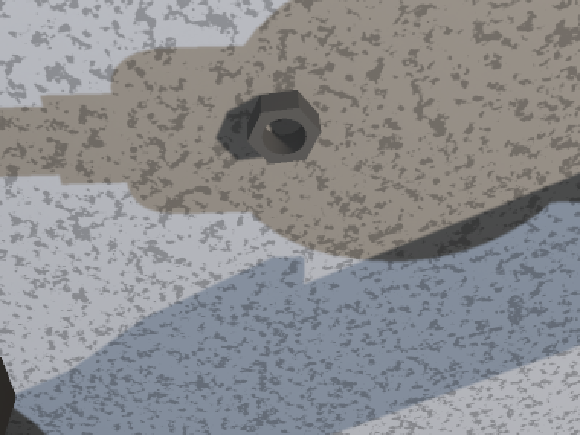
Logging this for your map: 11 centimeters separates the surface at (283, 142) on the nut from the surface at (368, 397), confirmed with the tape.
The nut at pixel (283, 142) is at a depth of 18 centimeters.
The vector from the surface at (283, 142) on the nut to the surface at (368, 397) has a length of 11 centimeters.
